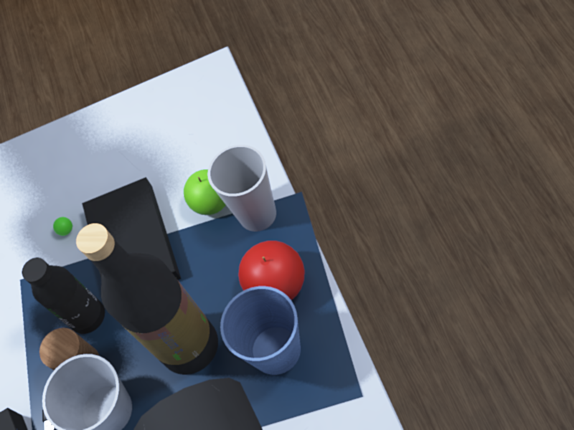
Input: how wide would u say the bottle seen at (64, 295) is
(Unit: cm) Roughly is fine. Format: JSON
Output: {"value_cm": 5}
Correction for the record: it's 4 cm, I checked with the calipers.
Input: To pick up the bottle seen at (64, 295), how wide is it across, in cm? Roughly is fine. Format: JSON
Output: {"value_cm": 4}
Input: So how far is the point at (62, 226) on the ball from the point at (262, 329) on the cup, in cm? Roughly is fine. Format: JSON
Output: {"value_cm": 27}
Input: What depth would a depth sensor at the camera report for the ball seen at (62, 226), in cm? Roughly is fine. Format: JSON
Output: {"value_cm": 93}
